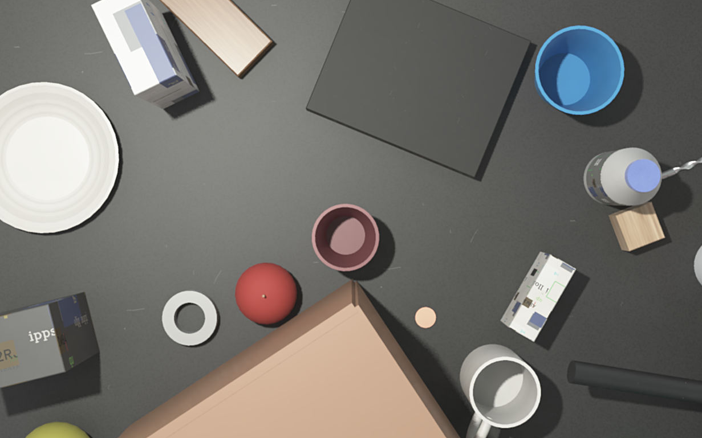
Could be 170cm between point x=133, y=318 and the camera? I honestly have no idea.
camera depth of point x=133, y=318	135cm
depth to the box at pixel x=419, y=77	132cm
